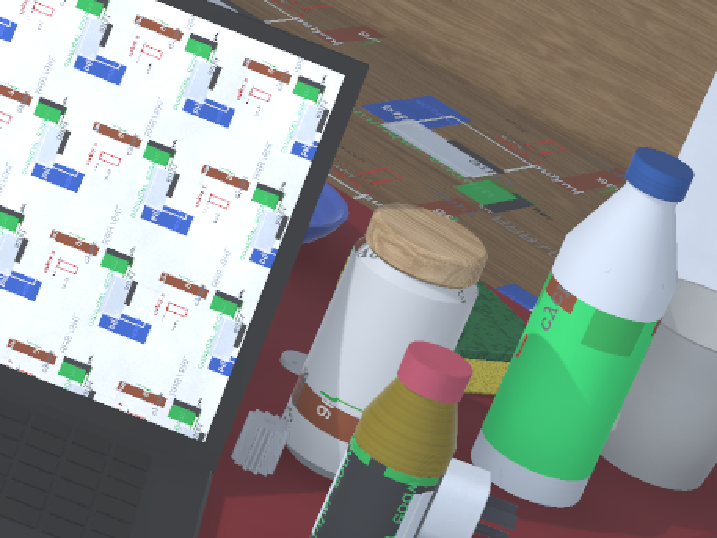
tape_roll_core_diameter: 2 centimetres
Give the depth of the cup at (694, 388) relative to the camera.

201 centimetres.

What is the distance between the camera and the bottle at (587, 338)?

193 centimetres.

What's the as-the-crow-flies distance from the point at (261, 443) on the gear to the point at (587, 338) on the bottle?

17 centimetres.

